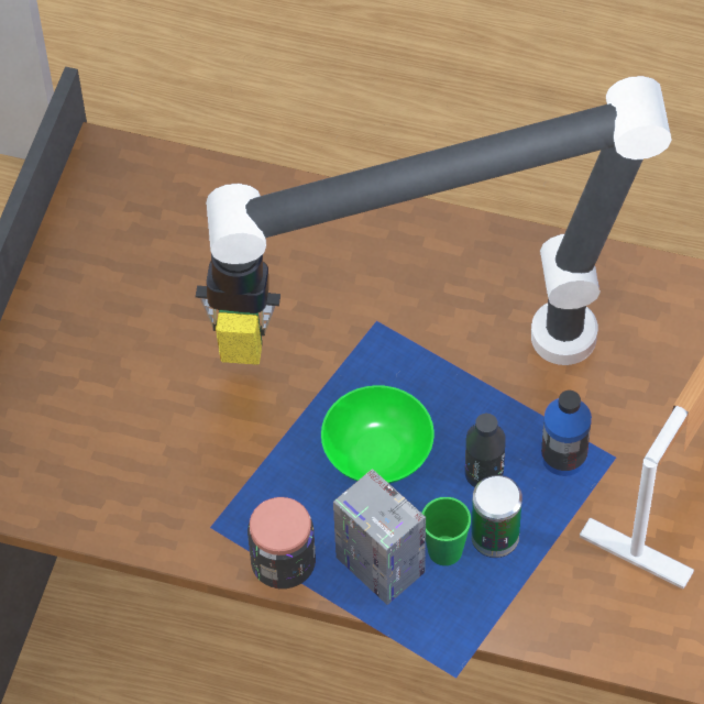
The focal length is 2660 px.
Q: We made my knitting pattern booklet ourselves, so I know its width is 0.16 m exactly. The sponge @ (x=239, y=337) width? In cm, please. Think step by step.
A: Depth ≈ 369.5 cm
Endpoints: (216, 335), (261, 339)
Size in pixels = √((261 − 216)² + (339 − 335)²) = 45 px
True size = depth × size in pixels ÷ focal length = 369.5 × 45 ÷ 2660 = 6.3 cm
